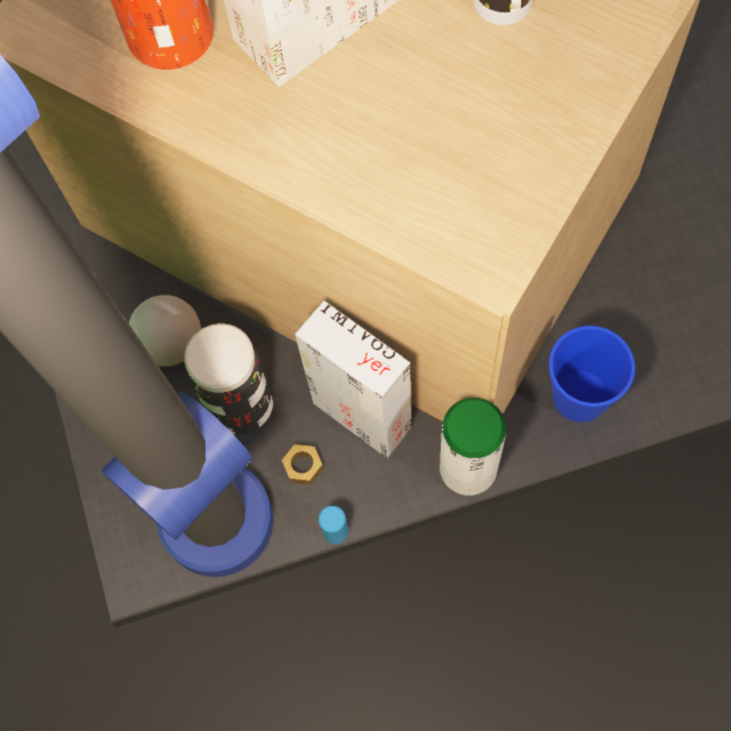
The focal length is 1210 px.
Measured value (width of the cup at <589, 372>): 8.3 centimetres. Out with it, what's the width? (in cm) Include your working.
True span ~ 8.3 cm (given)
No estimate is needed, so the answer is 8.3 cm.
